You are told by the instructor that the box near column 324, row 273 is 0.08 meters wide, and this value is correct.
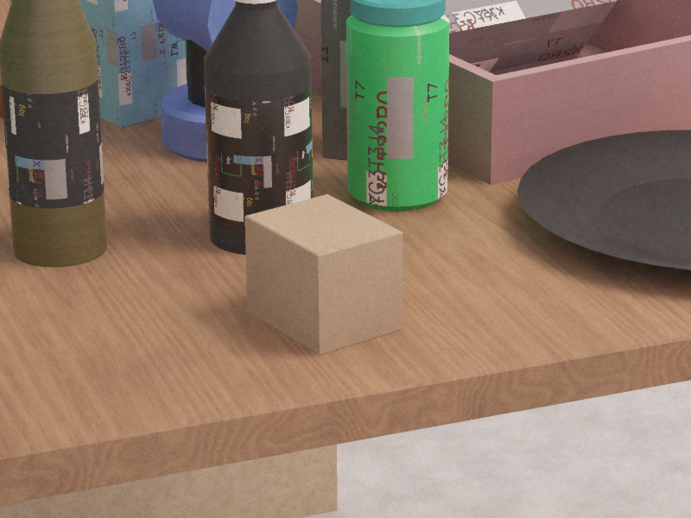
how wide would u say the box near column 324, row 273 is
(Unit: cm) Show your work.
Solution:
Physical size = 8.0 cm (as stated)
So the width is 8.0 cm.
